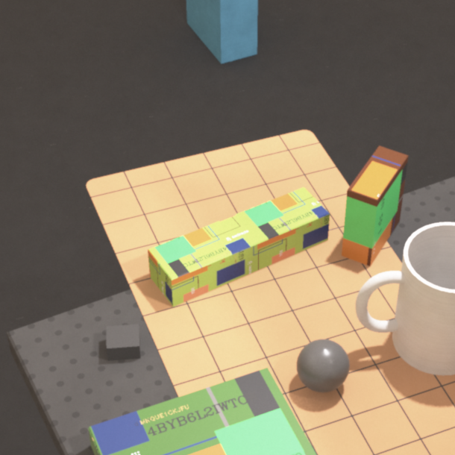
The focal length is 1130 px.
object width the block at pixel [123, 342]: 0.026 meters.
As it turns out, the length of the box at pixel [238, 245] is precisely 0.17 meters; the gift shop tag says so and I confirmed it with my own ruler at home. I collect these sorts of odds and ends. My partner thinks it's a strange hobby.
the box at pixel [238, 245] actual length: 0.17 meters.
